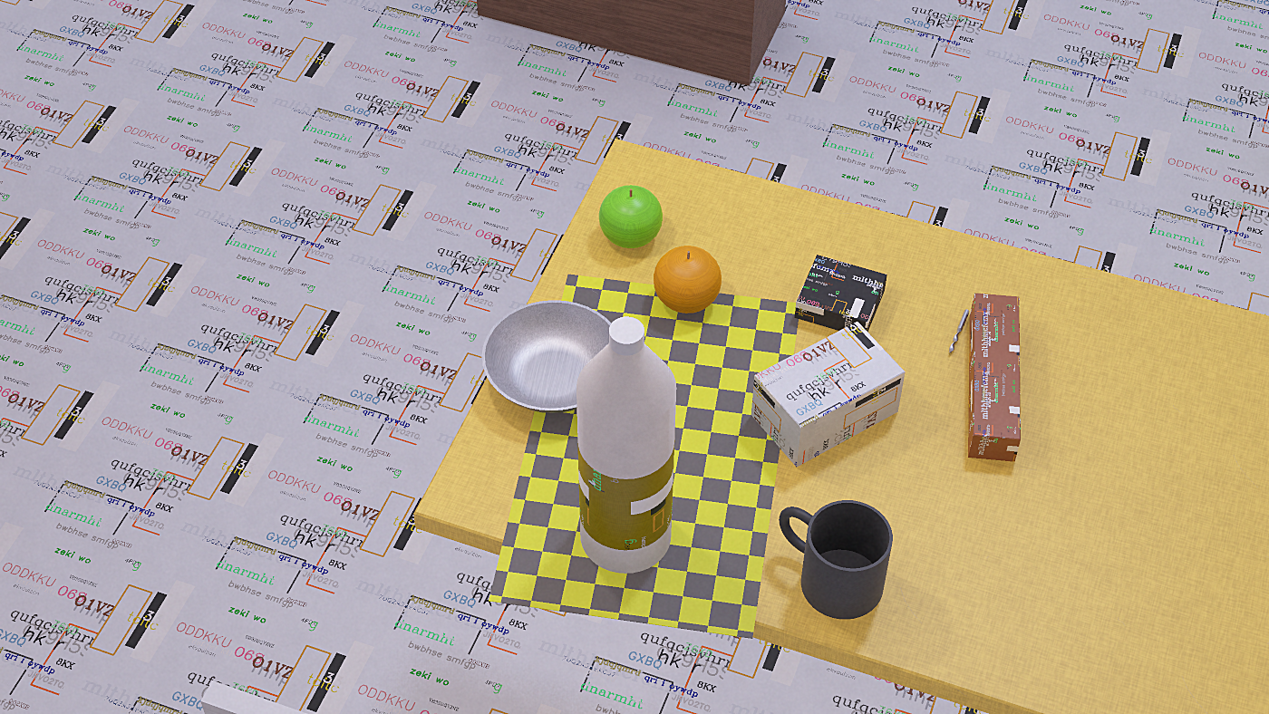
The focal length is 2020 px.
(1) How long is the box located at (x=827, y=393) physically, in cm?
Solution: 15 cm.
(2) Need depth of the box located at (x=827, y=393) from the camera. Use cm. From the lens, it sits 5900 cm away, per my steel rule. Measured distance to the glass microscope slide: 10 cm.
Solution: It looks closer to 198 cm, so I'd double-check that 5900 cm.
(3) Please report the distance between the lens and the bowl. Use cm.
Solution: 209 cm.
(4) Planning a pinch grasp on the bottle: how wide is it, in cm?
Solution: 9 cm.
